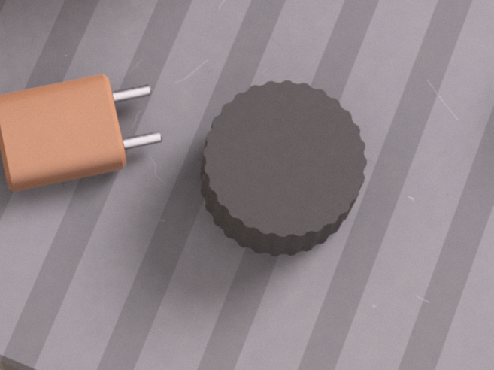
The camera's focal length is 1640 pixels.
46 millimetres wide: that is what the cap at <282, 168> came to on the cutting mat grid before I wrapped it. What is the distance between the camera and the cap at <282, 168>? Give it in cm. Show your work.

Physical size = 4.6 cm (your figure)
Endpoints: (203, 155), (363, 182)
Size in pixels = √((363 − 203)² + (182 − 155)²) = 162 px
Depth = focal length × physical size ÷ size in pixels = 1640 × 4.6 ÷ 162 = 46.6 cm
